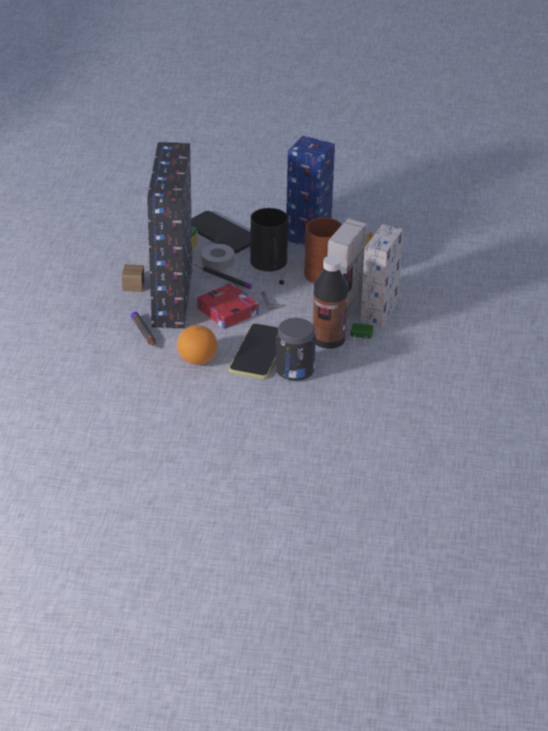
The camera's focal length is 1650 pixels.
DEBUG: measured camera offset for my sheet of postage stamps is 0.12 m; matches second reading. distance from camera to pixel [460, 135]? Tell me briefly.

I'd say 3.63 m.

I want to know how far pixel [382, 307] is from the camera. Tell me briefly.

The camera is 3.02 m from pixel [382, 307].

